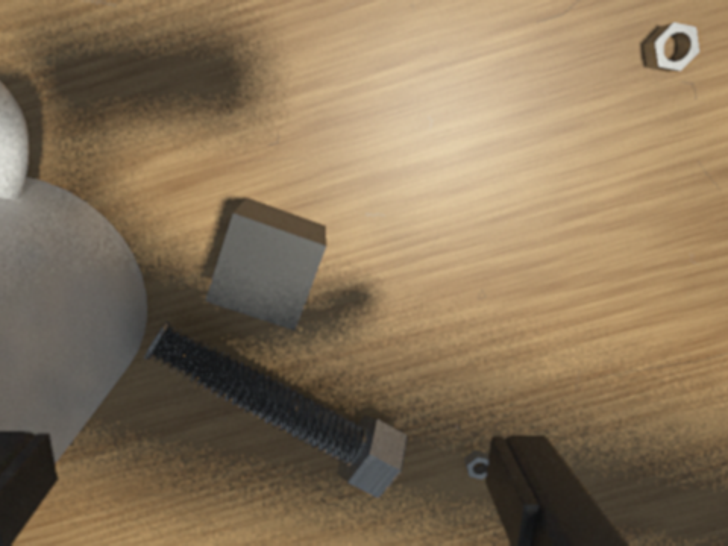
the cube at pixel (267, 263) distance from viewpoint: 16 centimeters.
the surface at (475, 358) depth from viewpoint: 21 centimeters.
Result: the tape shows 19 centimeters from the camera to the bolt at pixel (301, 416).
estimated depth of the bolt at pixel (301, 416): 19 centimeters.
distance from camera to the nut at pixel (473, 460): 22 centimeters.
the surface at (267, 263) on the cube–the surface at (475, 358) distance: 10 centimeters.
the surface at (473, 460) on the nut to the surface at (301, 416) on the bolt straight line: 8 centimeters.
